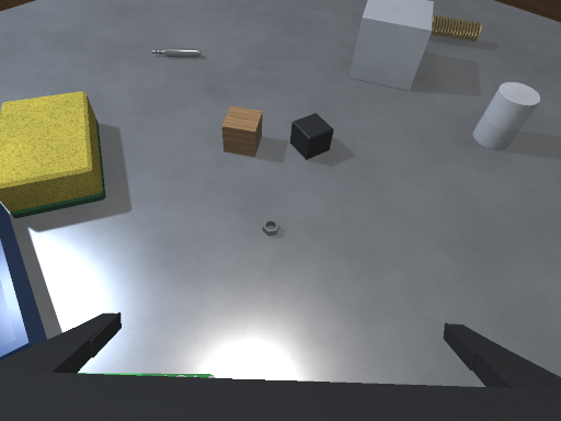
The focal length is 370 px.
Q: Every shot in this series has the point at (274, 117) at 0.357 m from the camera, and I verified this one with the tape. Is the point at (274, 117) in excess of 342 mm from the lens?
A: Yes
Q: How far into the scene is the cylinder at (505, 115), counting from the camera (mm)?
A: 320 mm
